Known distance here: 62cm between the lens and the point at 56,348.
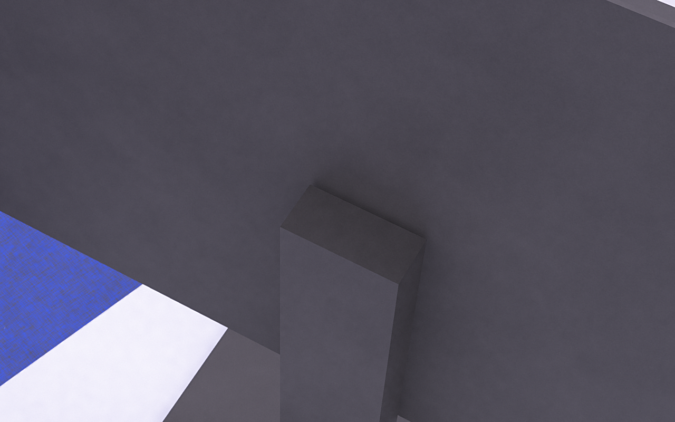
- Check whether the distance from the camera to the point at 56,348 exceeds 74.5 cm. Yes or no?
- No.
